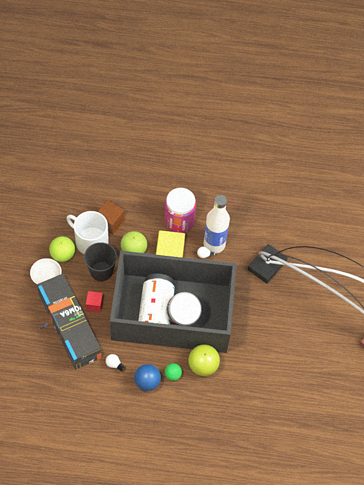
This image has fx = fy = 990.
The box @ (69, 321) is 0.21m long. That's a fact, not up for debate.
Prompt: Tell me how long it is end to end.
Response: Based on your figure, 0.21m.

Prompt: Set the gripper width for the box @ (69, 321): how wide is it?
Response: 0.07m

